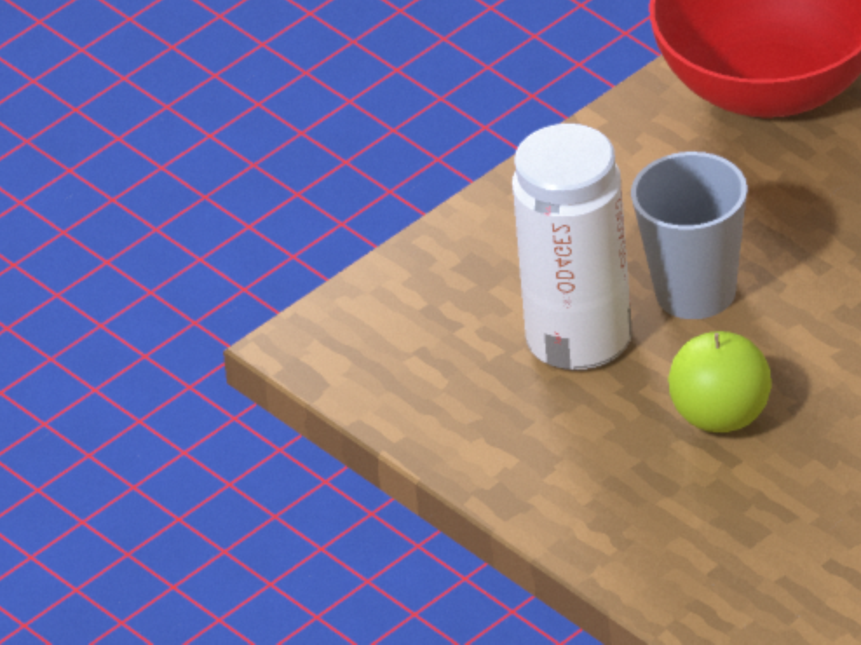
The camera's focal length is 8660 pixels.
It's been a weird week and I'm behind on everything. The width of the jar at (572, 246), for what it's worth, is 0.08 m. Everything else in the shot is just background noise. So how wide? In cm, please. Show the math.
Real size: about 8.0 cm (from the question)
There's nothing to calculate: the width is 8.0 cm.
